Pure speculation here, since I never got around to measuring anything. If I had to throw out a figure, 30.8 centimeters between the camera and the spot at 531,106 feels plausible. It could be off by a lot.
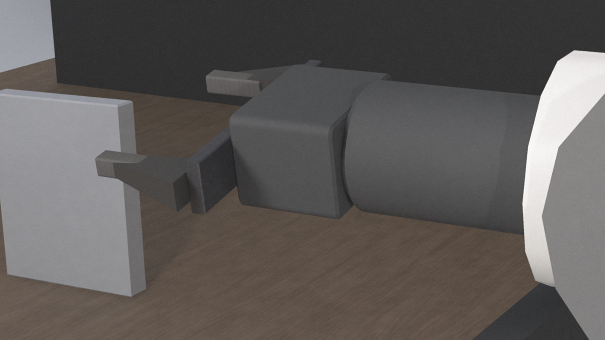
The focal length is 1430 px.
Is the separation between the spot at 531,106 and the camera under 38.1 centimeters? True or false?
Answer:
false
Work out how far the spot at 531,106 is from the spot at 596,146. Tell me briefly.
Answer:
Roughly 5.7 centimeters in a straight line.
